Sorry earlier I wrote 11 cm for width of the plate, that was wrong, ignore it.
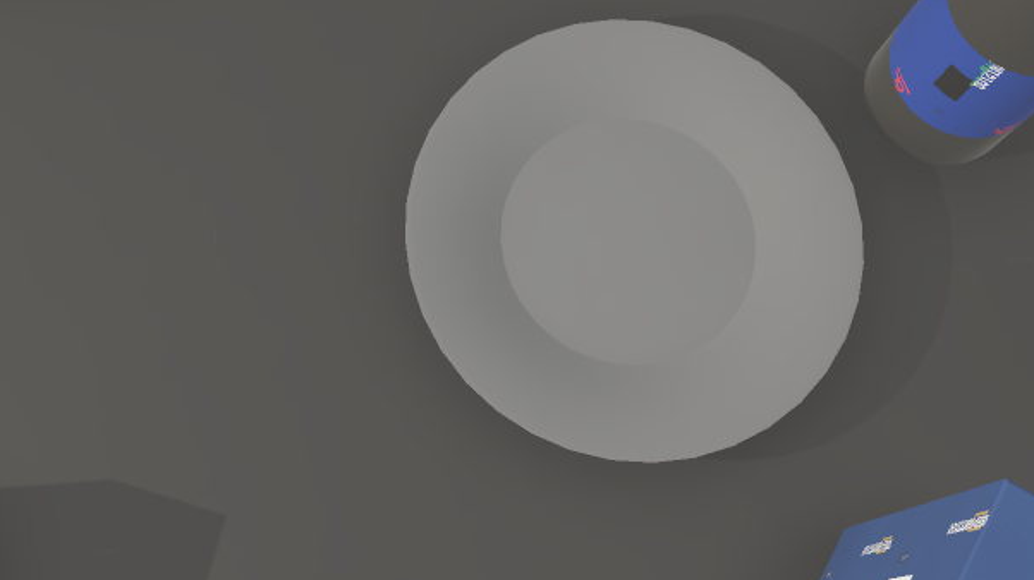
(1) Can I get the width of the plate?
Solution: 18 cm
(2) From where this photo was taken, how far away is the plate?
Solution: 73 cm
